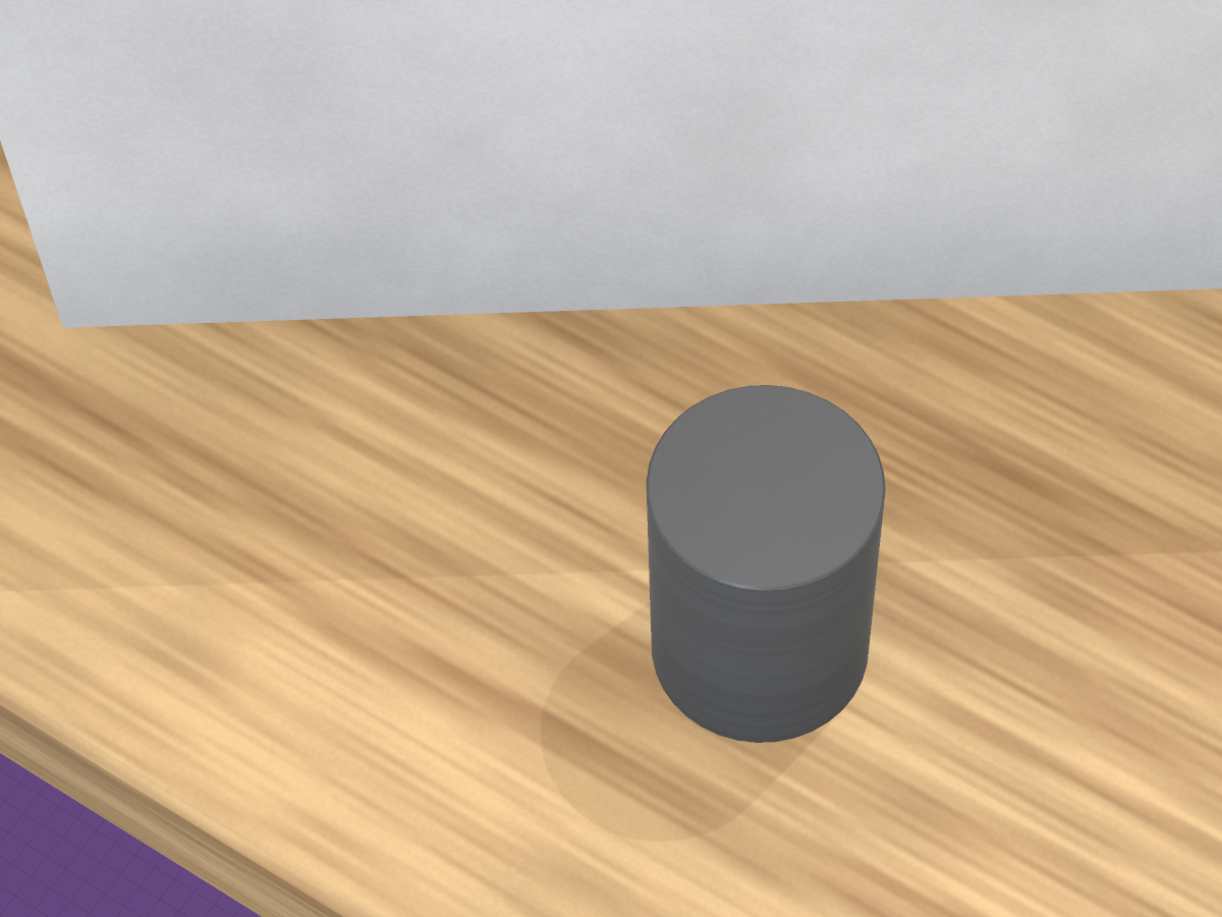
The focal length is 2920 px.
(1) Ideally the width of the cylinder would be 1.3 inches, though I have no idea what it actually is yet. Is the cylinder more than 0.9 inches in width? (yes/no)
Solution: yes
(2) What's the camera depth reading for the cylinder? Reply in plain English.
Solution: About 16.8 inches.
